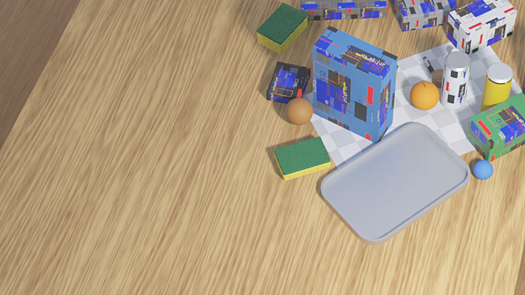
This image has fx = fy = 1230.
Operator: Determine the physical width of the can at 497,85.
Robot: It measures about 0.05 m.
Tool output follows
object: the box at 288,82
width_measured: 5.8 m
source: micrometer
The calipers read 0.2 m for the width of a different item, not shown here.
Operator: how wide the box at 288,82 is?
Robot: 5.8 m can't be right. It looks like about 0.08 m.
